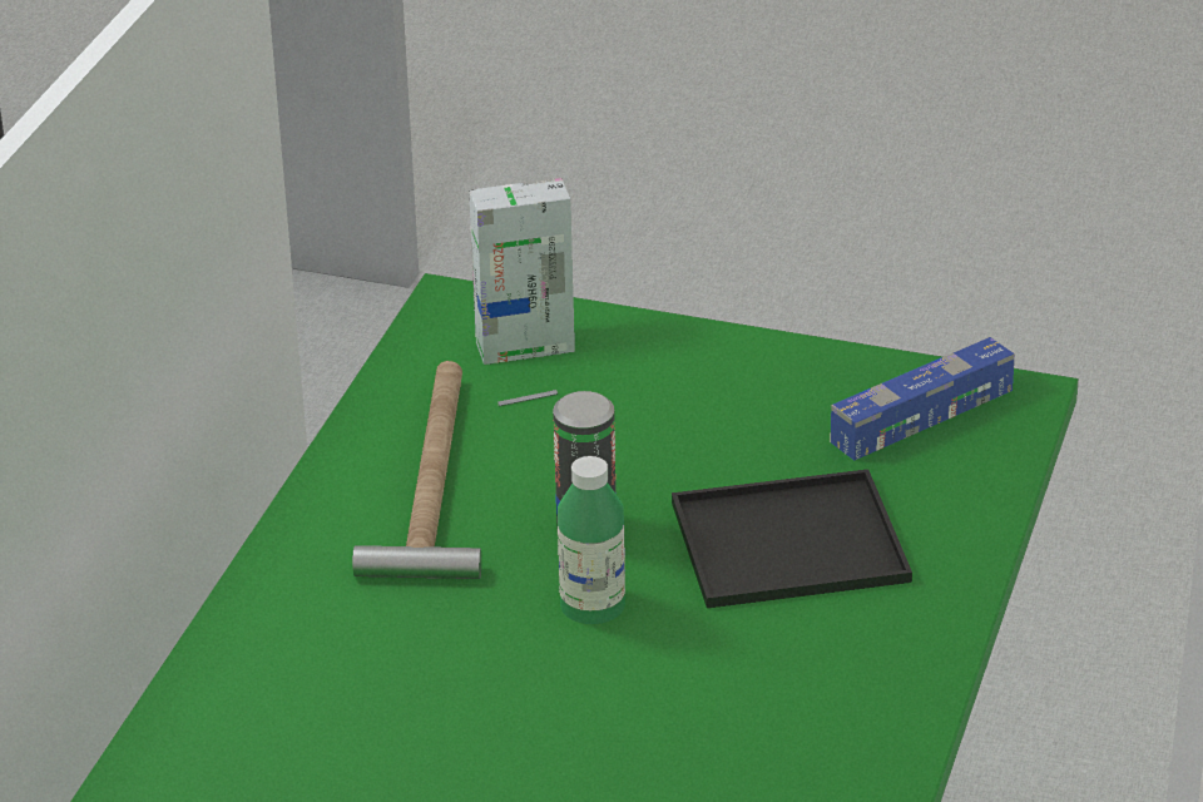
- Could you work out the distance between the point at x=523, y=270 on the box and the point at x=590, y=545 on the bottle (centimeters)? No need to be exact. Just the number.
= 41
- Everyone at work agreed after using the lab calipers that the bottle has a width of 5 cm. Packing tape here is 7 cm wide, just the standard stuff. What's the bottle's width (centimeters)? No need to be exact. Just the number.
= 5
